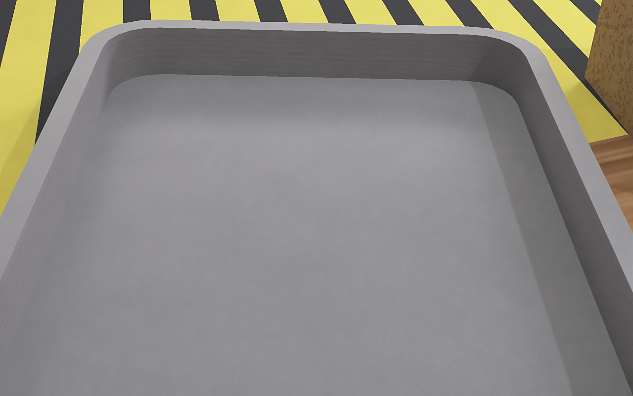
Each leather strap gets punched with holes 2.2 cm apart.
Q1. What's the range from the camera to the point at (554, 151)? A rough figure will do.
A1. 29 cm

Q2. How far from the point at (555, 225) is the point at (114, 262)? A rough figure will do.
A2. 13 cm

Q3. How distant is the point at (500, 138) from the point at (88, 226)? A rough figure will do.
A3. 15 cm

